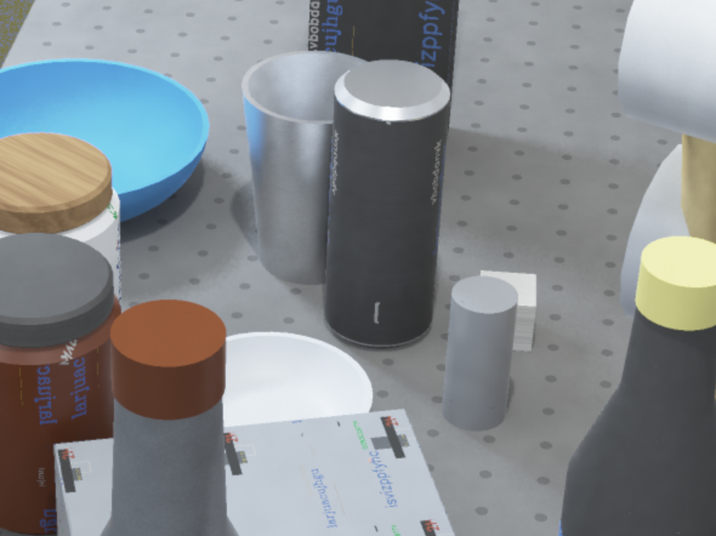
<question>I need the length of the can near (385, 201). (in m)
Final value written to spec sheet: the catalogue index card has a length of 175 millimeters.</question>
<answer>Estimated 0.14 m.</answer>
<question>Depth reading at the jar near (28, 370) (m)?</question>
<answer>Approximately 0.911 m.</answer>
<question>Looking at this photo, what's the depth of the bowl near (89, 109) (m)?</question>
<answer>It's about 1.235 m away.</answer>
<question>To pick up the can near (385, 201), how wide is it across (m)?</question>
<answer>It measures about 0.052 m.</answer>
